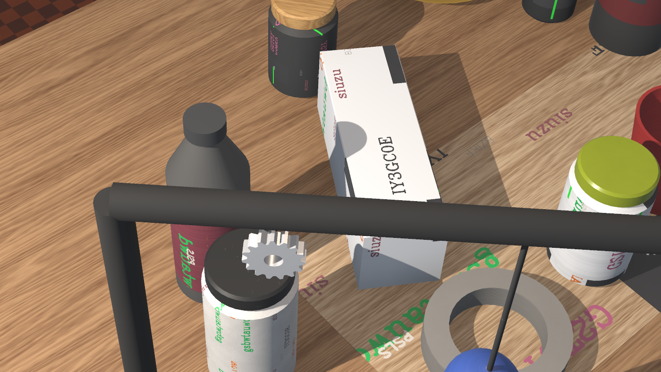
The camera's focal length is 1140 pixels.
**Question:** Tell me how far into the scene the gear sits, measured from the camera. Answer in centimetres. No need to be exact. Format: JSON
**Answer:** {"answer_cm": 50}

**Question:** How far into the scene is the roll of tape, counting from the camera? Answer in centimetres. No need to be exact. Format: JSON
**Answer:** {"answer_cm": 91}

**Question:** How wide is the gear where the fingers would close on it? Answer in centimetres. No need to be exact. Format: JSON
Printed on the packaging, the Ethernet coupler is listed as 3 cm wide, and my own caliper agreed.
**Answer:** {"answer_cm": 3}

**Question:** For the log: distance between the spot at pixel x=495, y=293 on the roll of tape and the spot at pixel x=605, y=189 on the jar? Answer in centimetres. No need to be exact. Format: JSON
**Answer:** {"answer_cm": 13}

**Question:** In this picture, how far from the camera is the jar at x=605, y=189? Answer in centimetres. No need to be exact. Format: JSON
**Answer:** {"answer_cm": 85}

